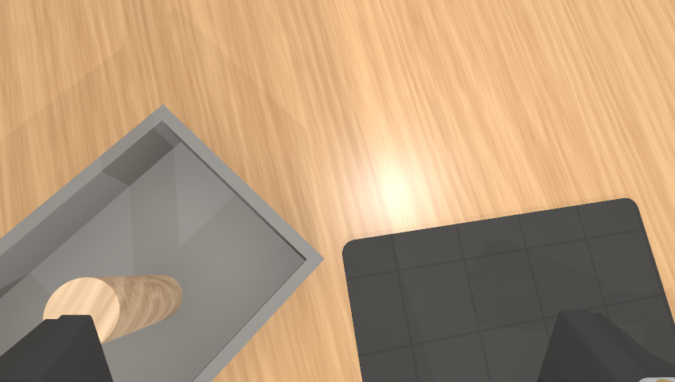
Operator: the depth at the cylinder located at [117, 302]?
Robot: 149 millimetres
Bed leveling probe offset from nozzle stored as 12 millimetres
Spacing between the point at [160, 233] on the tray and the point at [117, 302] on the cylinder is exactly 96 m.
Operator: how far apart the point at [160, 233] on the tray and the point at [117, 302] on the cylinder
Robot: Roughly 96 millimetres. The 96 m figure must have the wrong number or unit.
